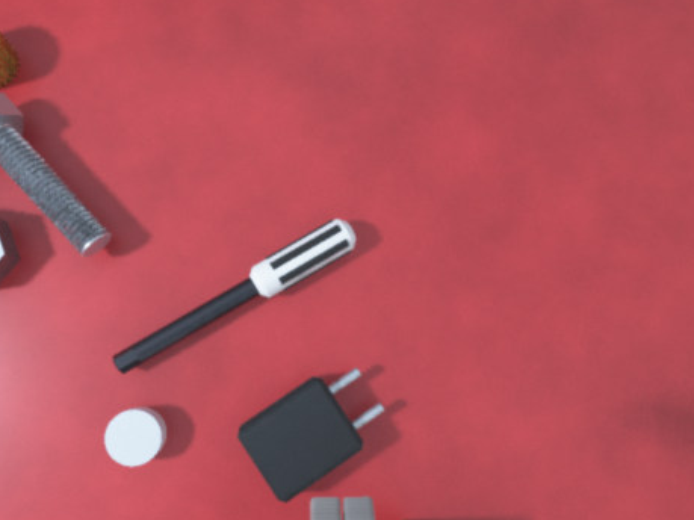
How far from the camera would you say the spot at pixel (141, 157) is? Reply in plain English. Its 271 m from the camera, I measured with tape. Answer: That 271 m doesn't fit this picture. I'd estimate 271 mm.
